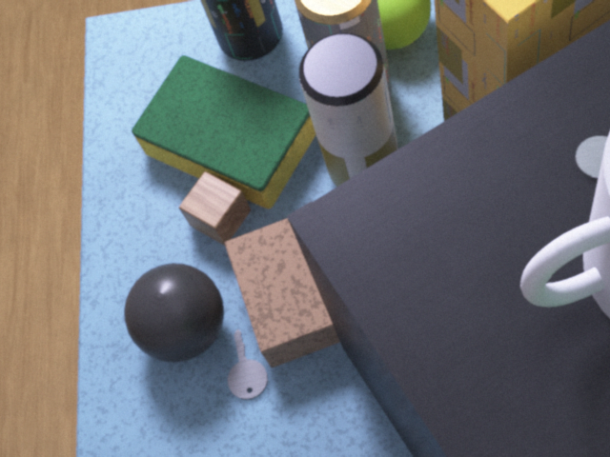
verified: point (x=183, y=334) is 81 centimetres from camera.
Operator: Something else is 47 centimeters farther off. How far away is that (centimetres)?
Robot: 128 centimeters
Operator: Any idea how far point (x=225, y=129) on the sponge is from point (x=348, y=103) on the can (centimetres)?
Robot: 17.8 centimeters
